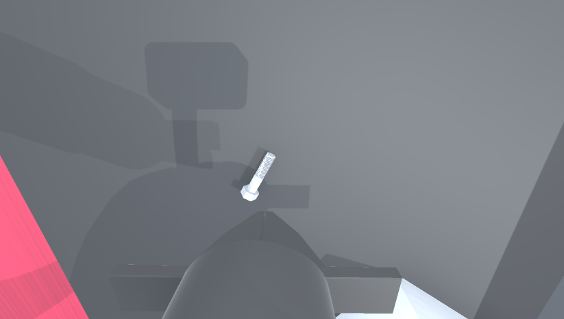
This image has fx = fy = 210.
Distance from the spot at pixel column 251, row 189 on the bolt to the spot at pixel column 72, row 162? approximately 5.9in
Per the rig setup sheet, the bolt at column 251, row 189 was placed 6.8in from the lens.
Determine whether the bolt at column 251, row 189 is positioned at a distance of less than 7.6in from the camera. yes
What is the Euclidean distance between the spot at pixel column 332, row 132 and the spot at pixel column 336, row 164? approximately 1.1in
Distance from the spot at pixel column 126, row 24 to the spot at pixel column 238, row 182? approximately 5.2in
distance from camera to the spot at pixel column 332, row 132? approximately 6.5in
